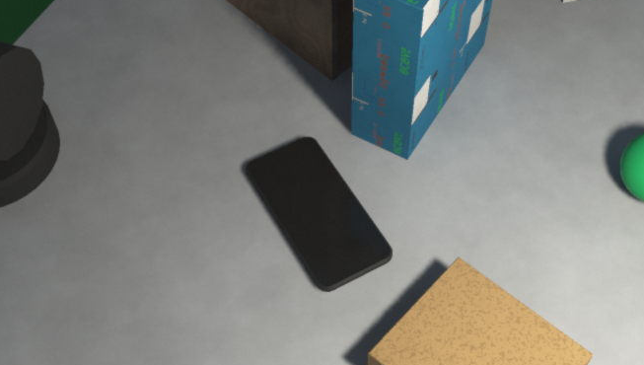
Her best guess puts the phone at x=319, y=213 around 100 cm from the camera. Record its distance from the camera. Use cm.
82 cm.

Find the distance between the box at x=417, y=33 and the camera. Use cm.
72.1 cm.

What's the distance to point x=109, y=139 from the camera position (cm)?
88.1 cm.

